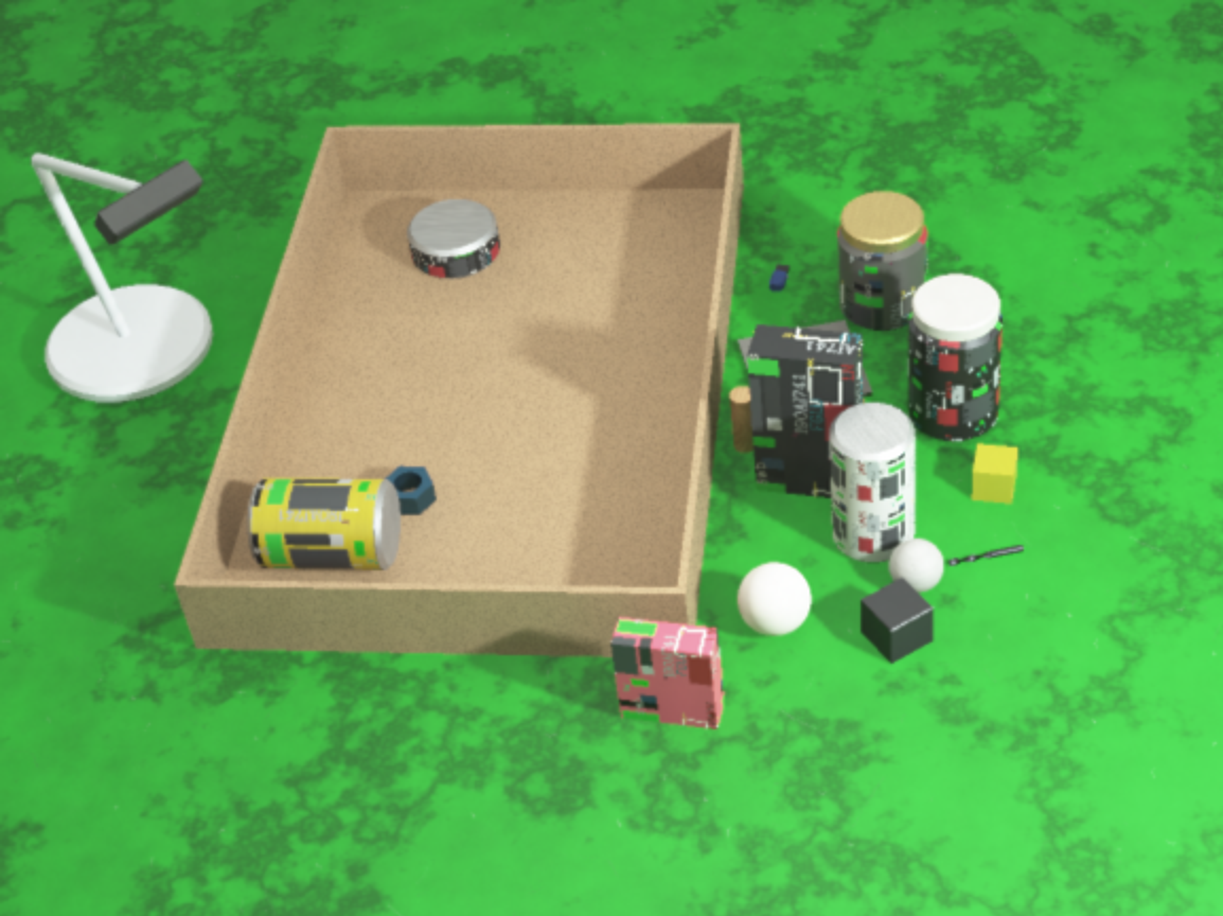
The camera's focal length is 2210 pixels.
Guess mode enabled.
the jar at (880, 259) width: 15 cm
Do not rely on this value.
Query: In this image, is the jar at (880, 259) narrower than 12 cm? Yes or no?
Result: yes
